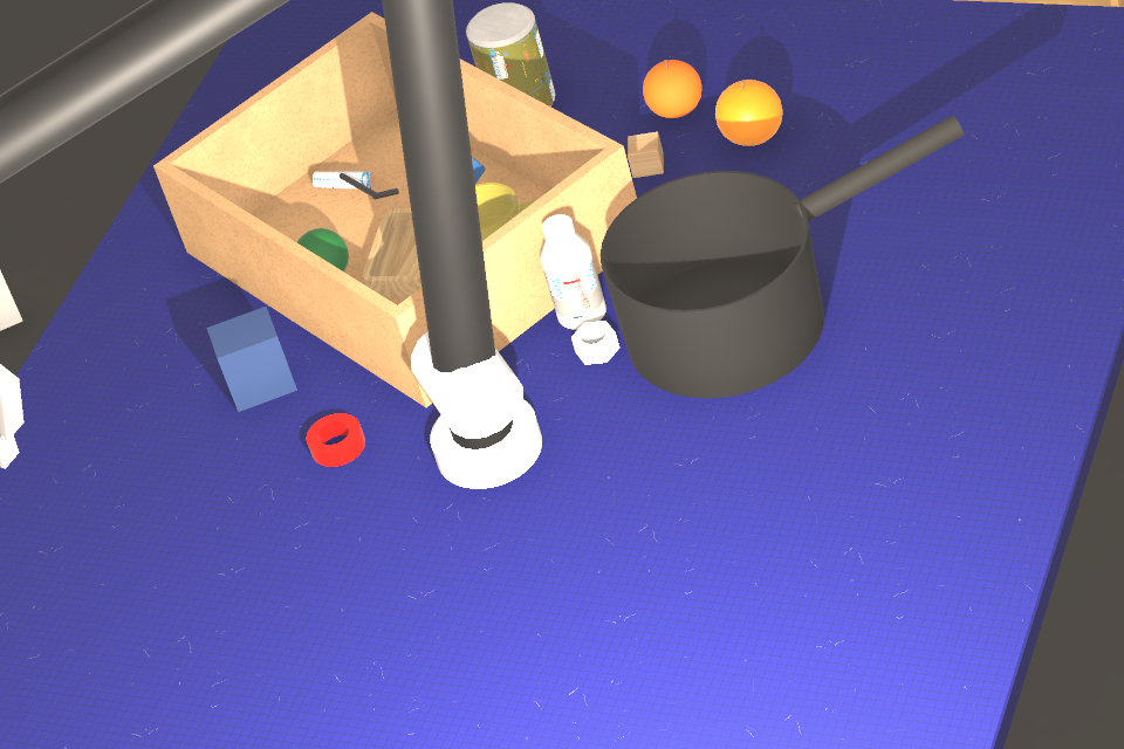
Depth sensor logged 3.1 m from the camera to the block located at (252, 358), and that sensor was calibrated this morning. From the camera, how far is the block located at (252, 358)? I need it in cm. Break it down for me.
Distance from the camera ≈ 310.0 cm (given)
Answer: 310.0 cm
